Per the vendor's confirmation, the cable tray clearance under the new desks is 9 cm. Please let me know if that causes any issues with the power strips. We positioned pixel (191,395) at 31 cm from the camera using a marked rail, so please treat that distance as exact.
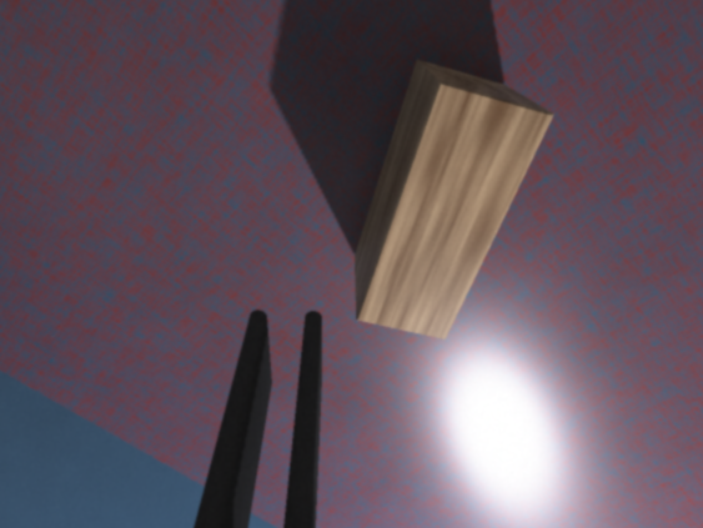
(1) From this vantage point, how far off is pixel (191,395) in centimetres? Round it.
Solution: The answer is 31 cm.
